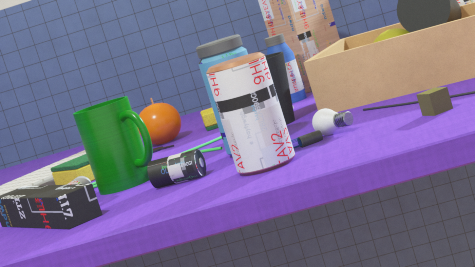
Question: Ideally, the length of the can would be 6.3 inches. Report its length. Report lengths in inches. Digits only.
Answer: 4.9

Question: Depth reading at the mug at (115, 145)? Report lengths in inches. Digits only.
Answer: 49.6

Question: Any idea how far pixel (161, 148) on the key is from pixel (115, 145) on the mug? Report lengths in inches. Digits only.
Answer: 10.4

